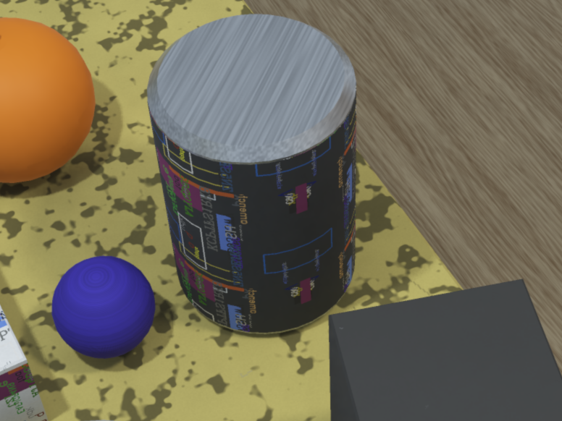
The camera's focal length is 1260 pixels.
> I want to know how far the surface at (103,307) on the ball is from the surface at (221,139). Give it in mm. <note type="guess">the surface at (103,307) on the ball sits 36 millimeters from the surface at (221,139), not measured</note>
90
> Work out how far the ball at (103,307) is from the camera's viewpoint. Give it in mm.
471
